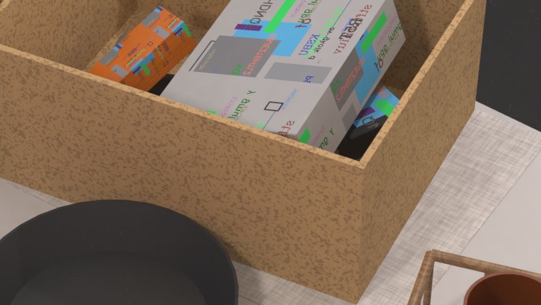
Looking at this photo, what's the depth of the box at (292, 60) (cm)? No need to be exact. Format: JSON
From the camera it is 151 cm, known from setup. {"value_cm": 151}
